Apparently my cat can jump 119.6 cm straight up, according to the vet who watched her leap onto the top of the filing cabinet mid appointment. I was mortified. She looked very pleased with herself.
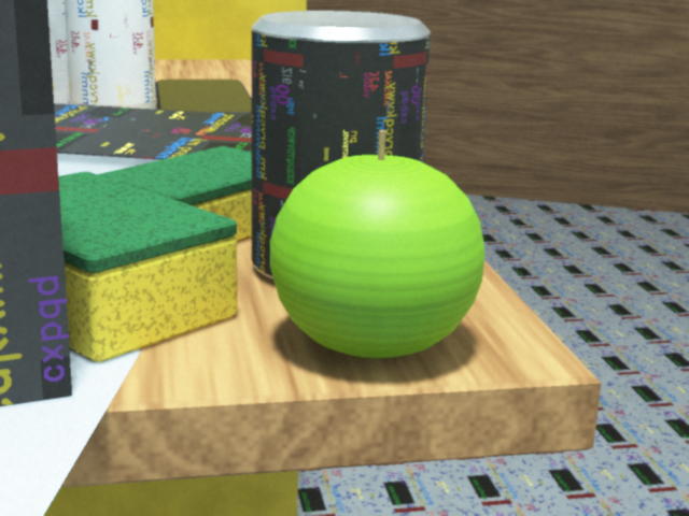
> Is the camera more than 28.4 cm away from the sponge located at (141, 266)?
yes
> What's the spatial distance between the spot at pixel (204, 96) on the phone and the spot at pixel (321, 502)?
110.2 cm
